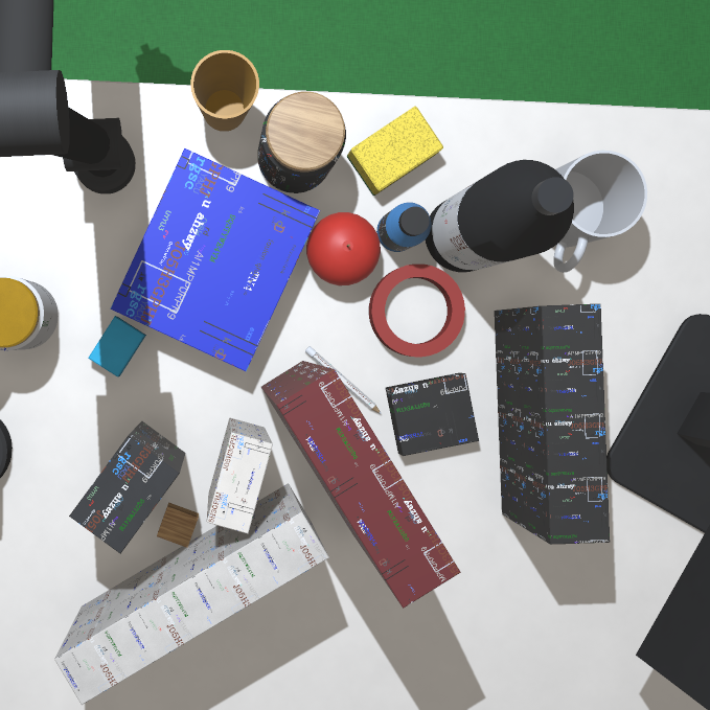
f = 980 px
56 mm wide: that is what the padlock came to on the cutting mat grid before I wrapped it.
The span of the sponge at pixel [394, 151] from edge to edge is 56 mm.
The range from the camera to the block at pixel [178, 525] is 1098 mm.
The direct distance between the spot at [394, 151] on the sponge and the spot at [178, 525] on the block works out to 484 mm.
